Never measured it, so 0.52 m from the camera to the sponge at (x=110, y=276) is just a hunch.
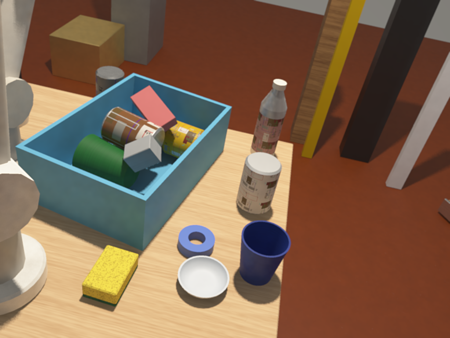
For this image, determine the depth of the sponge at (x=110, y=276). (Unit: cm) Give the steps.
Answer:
True size ≈ 9.0 cm
Edge pixels: (96, 300), (123, 250)
Size in the image = √((123 − 96)² + (300 − 250)²) = 57 px
Focal length ≈ 430 px
Depth = focal length × true size / size in the image = 430 × 9.0 / 57 = 67.9 cm
